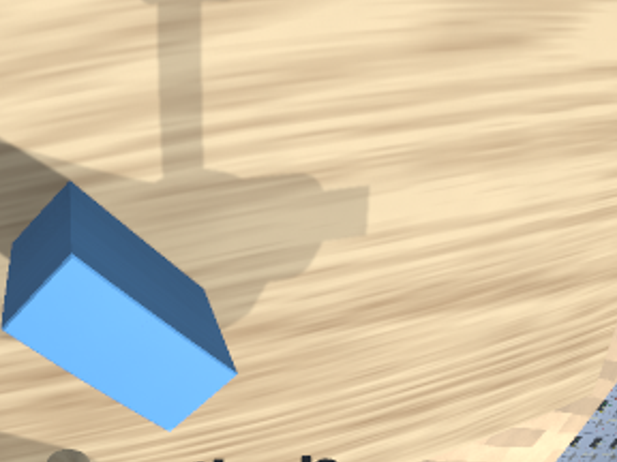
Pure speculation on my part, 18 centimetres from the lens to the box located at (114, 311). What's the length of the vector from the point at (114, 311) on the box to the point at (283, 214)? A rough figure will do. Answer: Approximately 10 centimetres
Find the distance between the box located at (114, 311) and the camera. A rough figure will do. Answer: Approximately 19 centimetres
